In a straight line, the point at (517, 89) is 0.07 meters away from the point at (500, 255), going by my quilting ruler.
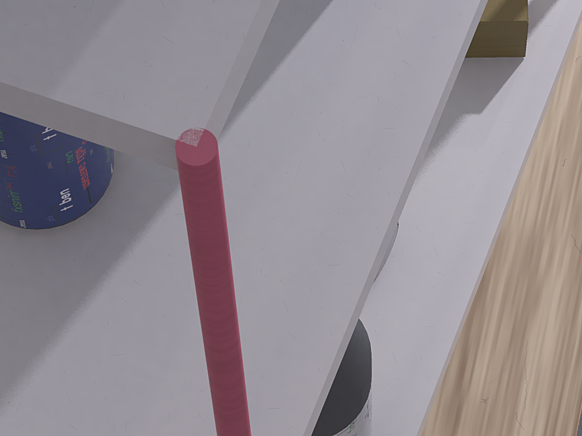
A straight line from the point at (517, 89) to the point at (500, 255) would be 0.07 meters long.
